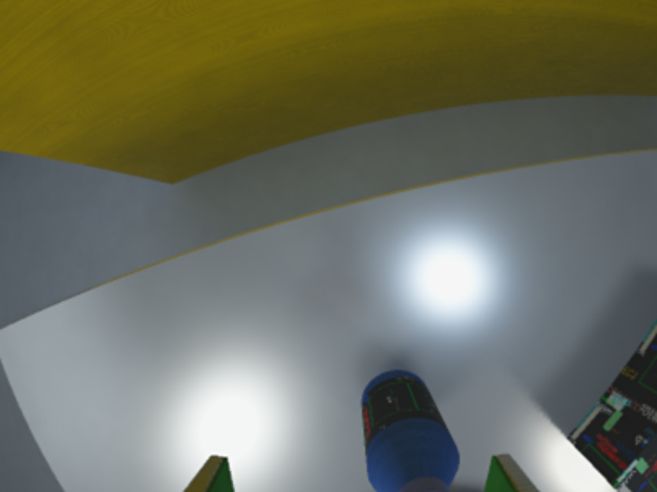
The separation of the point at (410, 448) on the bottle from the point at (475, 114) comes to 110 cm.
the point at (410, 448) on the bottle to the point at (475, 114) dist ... 110 cm
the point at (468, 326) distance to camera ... 30.2 cm
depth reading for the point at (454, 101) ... 99.3 cm
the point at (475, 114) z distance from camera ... 105.1 cm
